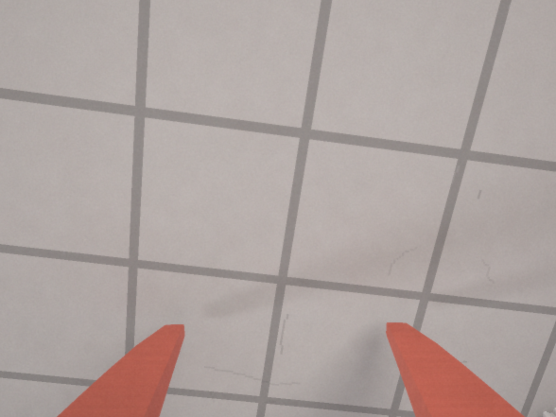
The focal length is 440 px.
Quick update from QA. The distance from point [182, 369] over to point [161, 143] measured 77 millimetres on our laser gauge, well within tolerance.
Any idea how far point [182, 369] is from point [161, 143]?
Straight line: 77 millimetres.
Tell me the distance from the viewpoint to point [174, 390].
151 millimetres.
